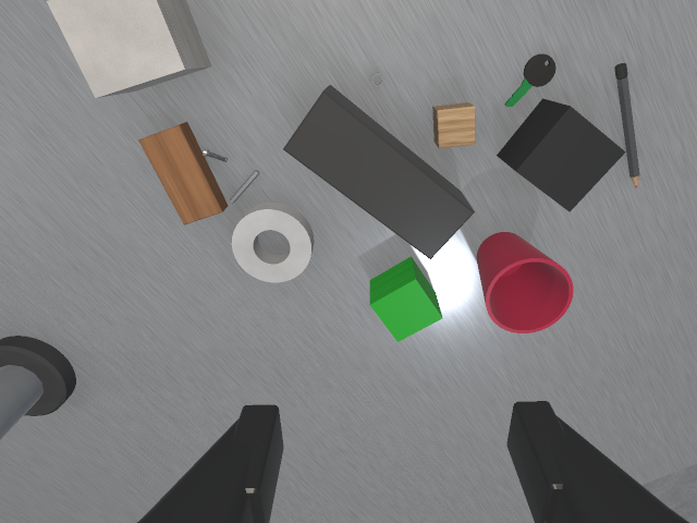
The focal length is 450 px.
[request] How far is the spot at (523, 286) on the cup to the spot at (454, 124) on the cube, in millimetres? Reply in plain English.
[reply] About 154 millimetres apart.
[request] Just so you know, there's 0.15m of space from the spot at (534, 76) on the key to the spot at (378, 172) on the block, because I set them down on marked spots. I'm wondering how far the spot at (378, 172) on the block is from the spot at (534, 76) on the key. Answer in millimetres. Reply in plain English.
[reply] Based on your figure, 150 millimetres.
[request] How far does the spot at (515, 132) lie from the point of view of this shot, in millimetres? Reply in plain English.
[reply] 373 millimetres.
